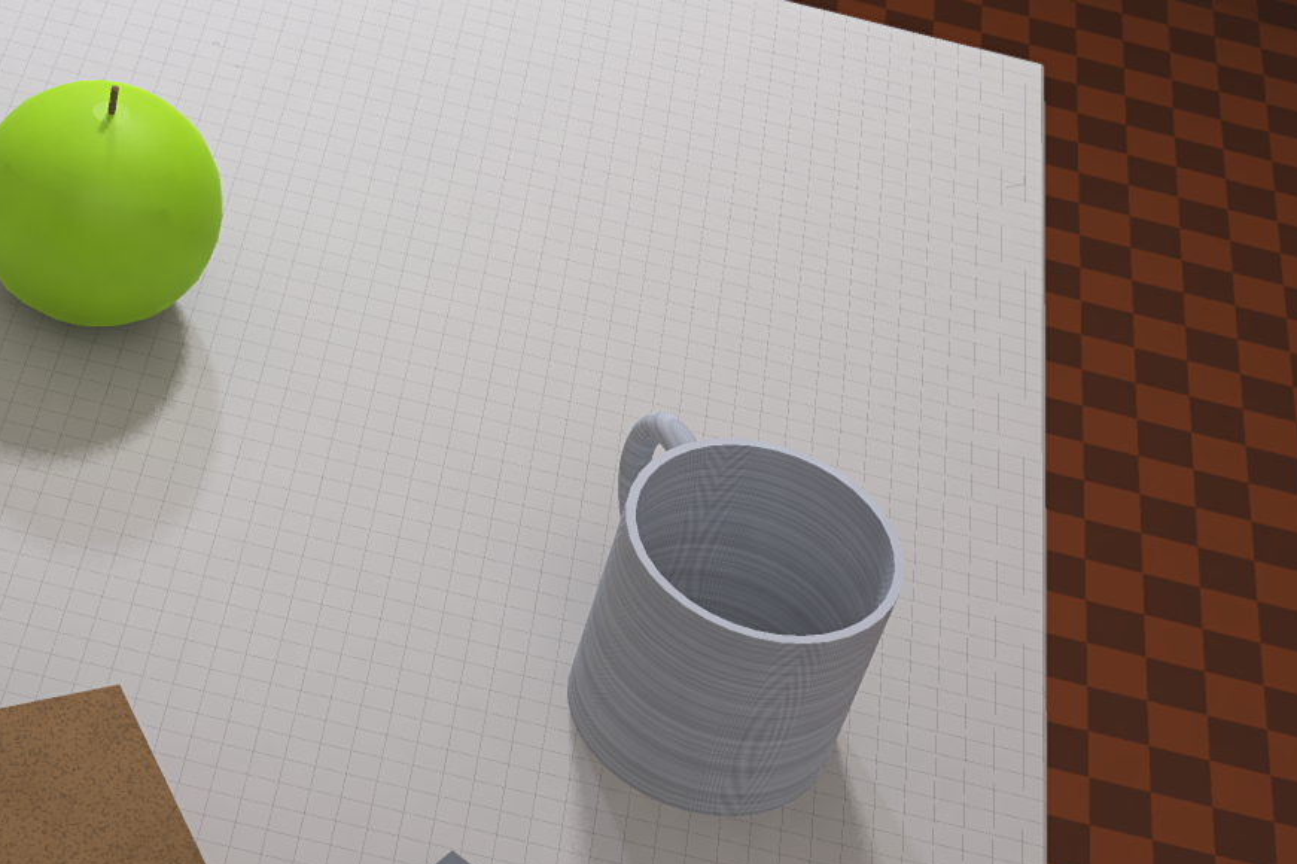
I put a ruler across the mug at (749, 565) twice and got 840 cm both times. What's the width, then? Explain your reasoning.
840 cm can't be right, so I'll go by the picture.
Distance ≈ 91.8 cm
Opposite edges: (598, 589), (867, 666)
Span in pixels = √((867 − 598)² + (666 − 589)²) = 280 px
Focal length ≈ 3080 px
Physical span = distance × span in pixels ÷ focal length = 91.8 × 280 ÷ 3080 = 8.3 cm
